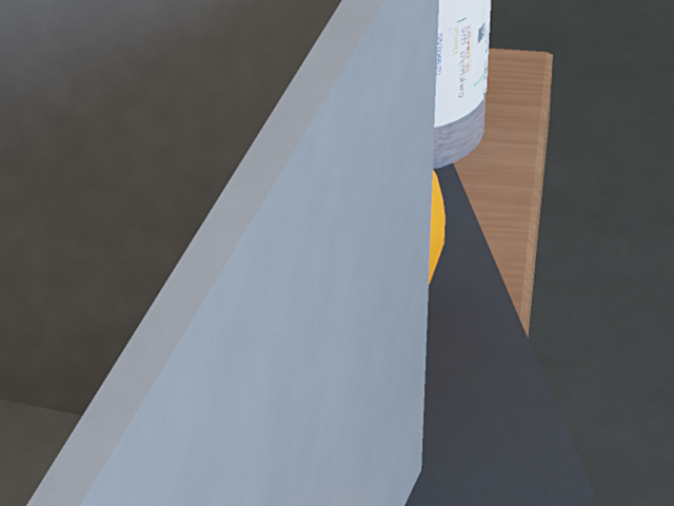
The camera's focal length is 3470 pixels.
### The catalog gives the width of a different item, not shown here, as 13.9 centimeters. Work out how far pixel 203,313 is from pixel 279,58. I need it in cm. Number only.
18

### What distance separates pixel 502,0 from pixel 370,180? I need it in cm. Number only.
192.8

